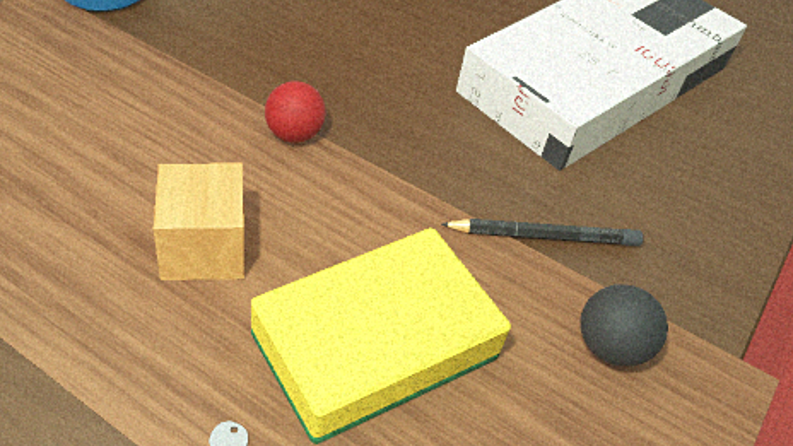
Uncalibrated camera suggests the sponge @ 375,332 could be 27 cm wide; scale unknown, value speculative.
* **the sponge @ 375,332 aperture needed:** 8 cm.
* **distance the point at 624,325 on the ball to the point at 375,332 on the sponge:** 13 cm.
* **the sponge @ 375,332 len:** 12 cm.
